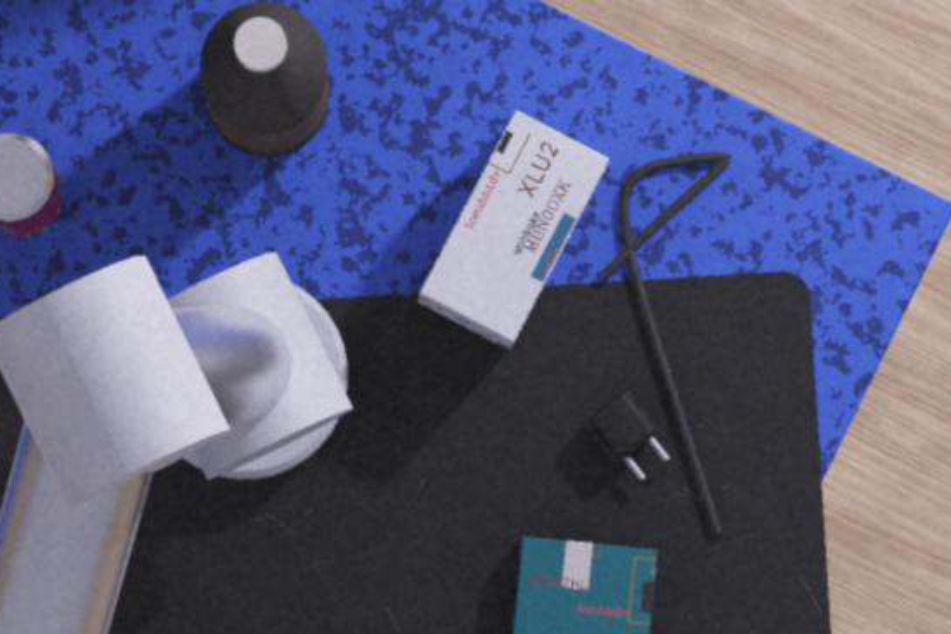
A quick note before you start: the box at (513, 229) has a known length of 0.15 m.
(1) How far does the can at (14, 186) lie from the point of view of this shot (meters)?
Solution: Approx. 4.29 meters
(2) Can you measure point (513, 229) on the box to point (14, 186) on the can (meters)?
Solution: Approx. 0.35 meters
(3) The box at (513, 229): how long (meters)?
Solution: 0.15 meters
